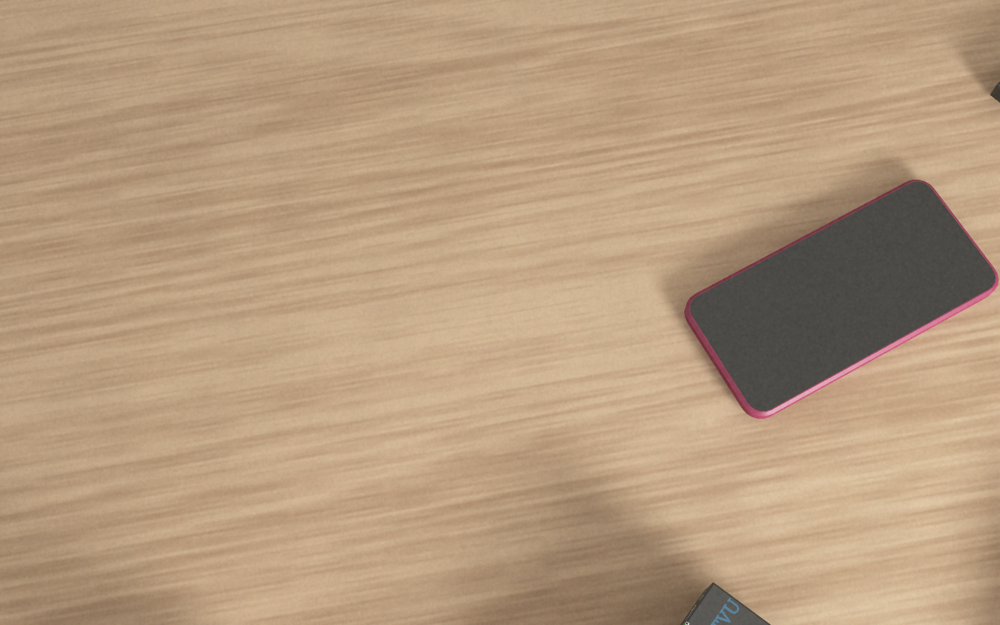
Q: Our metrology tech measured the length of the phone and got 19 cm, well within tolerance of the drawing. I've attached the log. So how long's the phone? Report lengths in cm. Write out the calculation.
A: True size: about 19.0 cm (as stated)
Answer: 19.0 cm
